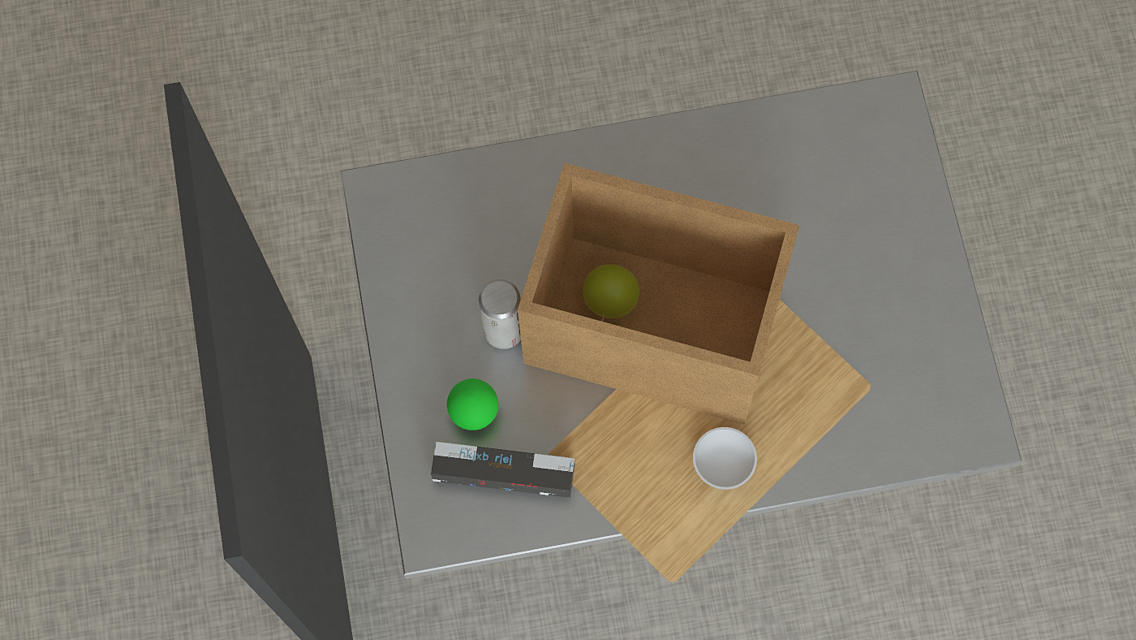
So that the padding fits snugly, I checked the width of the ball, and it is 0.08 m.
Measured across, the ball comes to 0.08 m.
